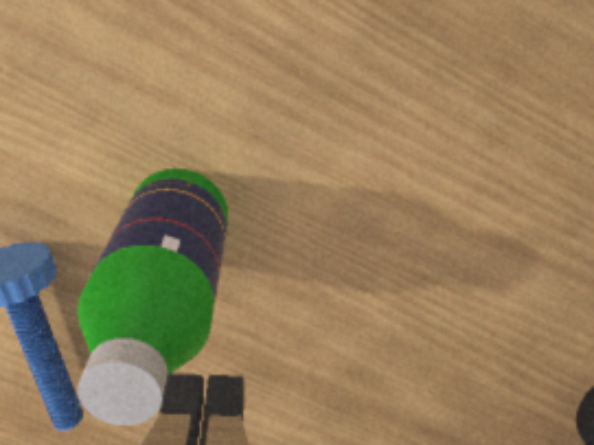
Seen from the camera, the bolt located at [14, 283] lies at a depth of 29.7 cm.
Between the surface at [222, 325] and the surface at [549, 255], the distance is 20.1 cm.
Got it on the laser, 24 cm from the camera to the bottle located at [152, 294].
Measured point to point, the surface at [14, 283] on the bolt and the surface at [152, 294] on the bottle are 12.8 cm apart.
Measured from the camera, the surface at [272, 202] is 35.5 cm away.
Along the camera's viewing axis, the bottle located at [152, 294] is 24 cm out.
